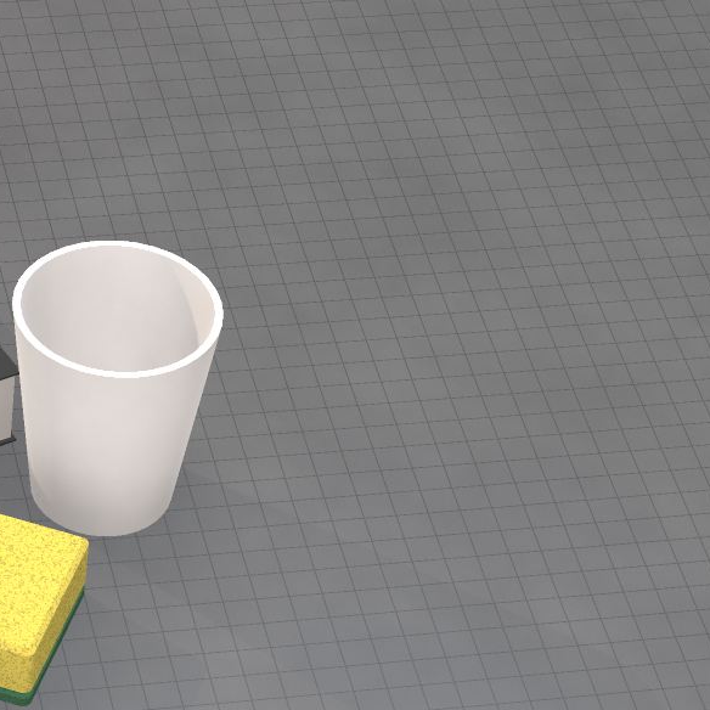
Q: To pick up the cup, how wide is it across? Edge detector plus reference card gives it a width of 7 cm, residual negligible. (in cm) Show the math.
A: Actual size = 7.0 cm (given)
So the width is 7.0 cm.
